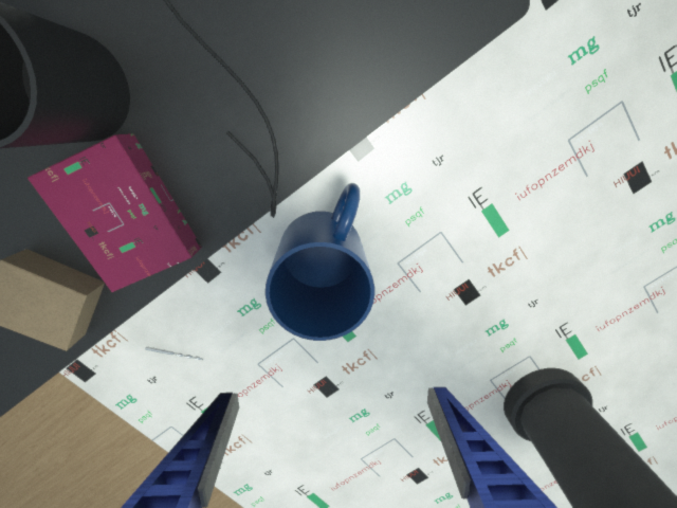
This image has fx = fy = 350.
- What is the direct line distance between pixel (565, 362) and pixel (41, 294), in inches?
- 20.3 inches.
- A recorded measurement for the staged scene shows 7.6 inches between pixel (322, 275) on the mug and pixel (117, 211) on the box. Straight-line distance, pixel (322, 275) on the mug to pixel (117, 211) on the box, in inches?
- 7.6 inches.
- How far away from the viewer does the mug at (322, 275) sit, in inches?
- 14.3 inches.
